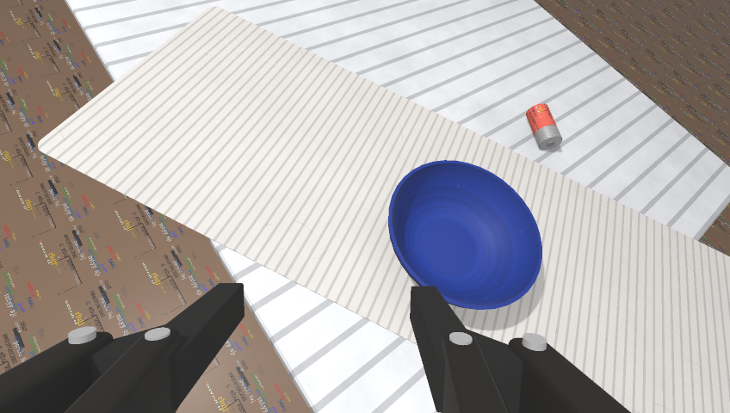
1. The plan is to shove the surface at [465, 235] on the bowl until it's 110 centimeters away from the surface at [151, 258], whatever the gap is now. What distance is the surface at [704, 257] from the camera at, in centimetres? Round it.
42
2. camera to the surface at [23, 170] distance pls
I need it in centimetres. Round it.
109
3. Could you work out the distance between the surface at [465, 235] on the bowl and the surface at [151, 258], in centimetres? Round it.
98
